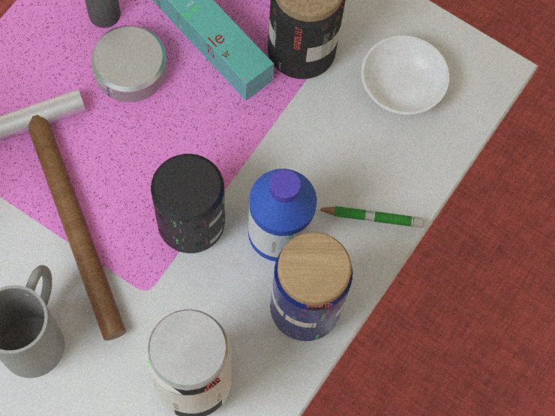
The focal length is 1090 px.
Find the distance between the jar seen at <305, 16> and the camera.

44.5 inches

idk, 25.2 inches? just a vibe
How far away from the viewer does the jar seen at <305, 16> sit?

44.5 inches

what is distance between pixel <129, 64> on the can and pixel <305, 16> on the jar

8.6 inches

